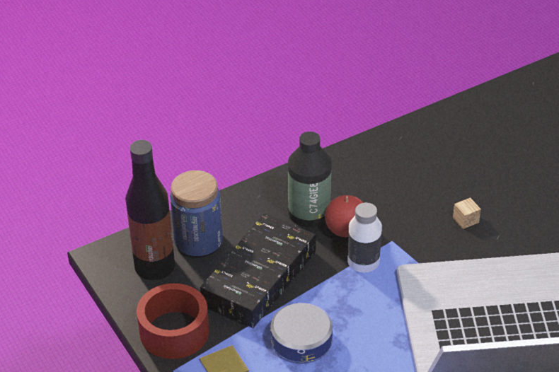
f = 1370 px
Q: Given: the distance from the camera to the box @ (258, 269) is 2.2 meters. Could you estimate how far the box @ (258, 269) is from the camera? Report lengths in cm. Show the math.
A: Depth ≈ 220.0 cm (given)
So the depth is 220.0 cm.
